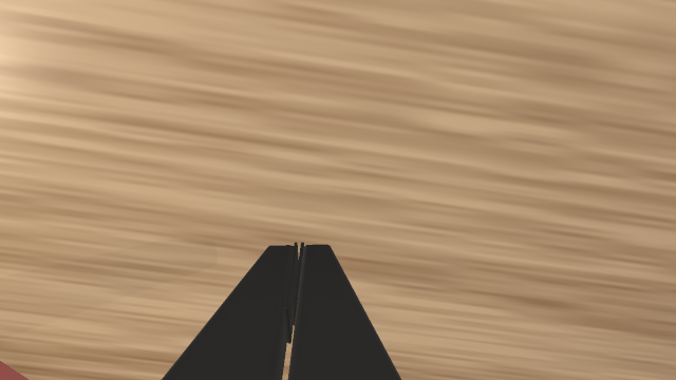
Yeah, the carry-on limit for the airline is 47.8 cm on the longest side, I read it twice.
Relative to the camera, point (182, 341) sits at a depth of 14.2 cm.
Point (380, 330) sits 13.9 cm from the camera.
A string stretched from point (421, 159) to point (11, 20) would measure 9.5 cm.
